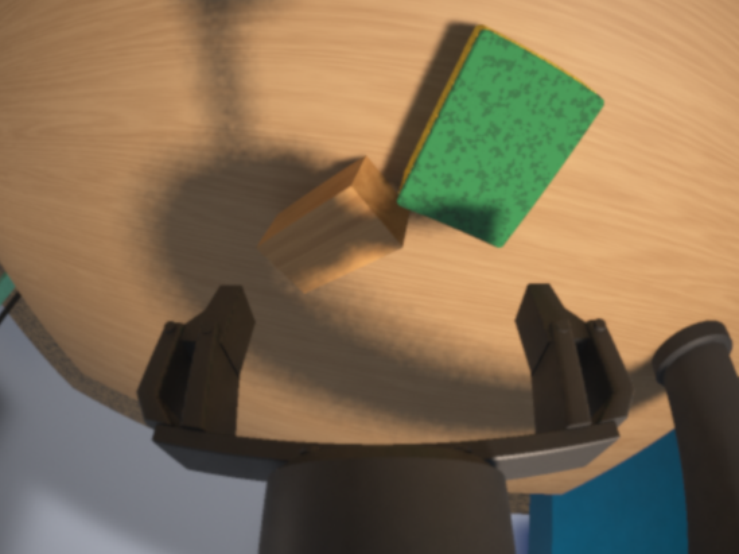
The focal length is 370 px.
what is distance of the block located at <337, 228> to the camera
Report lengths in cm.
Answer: 20.3cm.
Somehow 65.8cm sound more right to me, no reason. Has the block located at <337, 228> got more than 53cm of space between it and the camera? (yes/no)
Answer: No.
